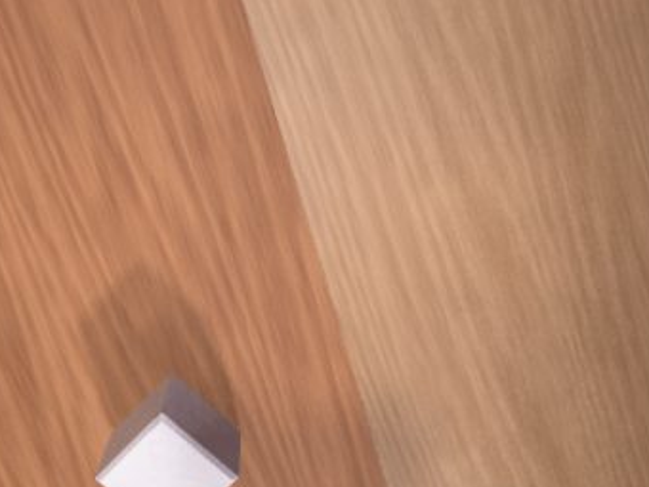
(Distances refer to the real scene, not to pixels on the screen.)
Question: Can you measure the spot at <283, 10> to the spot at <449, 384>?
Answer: Straight line: 13cm.

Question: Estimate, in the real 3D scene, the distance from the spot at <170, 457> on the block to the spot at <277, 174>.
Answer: Looks like 9cm.

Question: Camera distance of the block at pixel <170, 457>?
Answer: 21cm or so.

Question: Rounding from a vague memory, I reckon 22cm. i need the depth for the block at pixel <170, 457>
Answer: Close to 21cm.

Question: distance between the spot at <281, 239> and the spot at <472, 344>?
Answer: Around 7cm, point to point.

